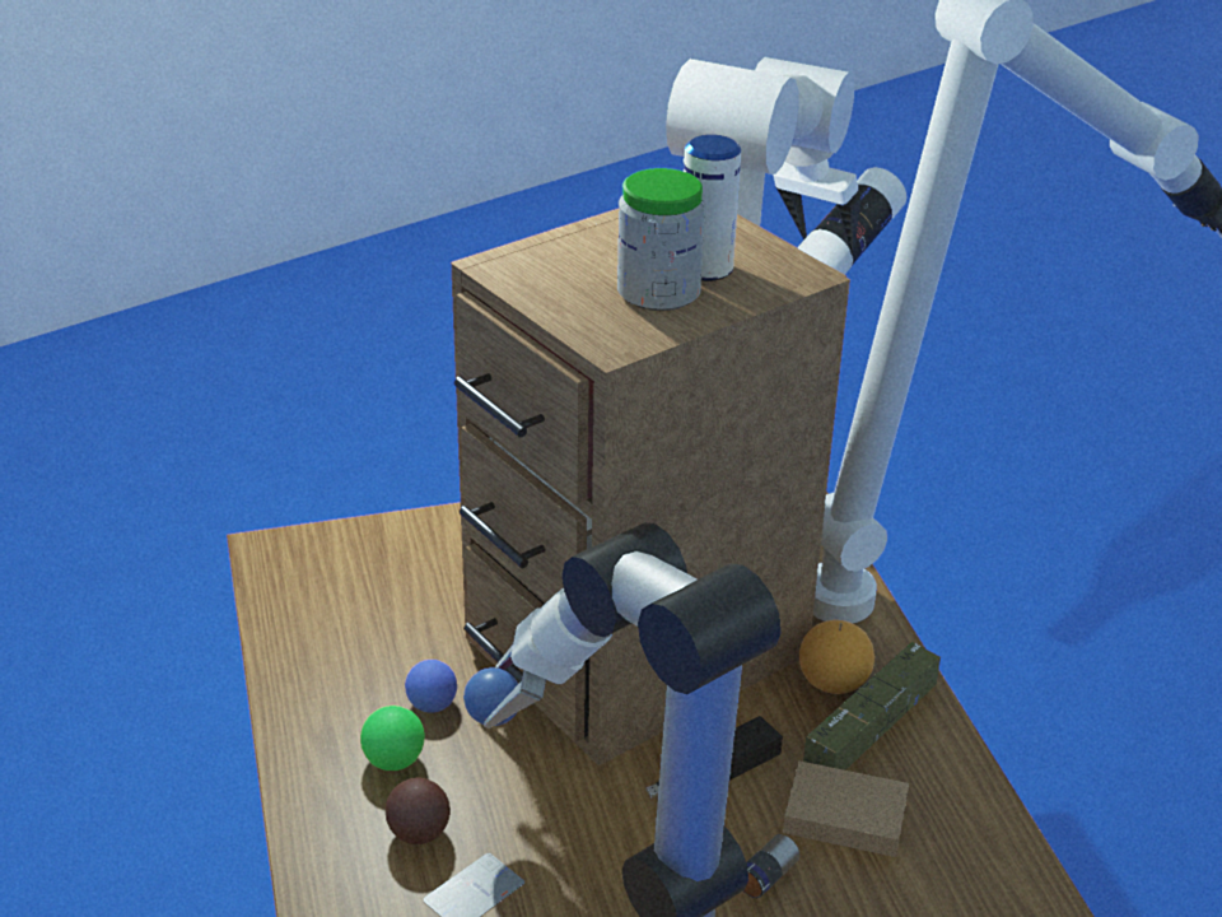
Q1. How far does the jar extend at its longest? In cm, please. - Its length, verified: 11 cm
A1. 11 cm

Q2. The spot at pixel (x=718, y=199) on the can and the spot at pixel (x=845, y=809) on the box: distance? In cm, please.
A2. about 52 cm

